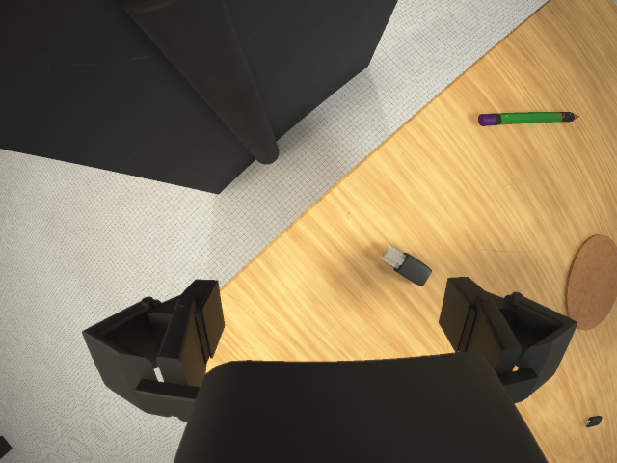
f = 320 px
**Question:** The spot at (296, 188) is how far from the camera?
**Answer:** Approximately 111.3 cm.

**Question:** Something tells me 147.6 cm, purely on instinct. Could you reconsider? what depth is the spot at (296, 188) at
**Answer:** The camera is 111.3 cm from the spot at (296, 188).

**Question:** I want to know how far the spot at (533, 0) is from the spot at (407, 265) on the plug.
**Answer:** It comes to 186.8 cm.

